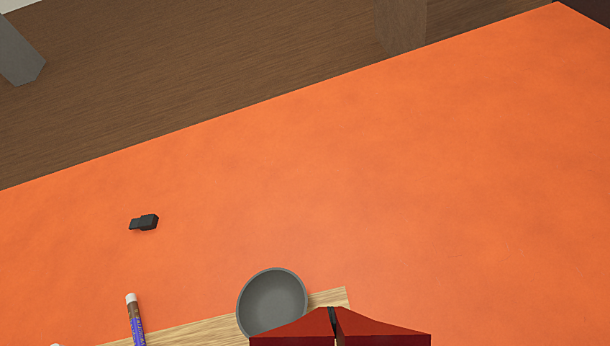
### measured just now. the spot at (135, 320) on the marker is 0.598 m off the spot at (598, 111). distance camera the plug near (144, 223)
0.447 m

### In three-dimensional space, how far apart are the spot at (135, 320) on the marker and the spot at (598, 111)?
0.598 m

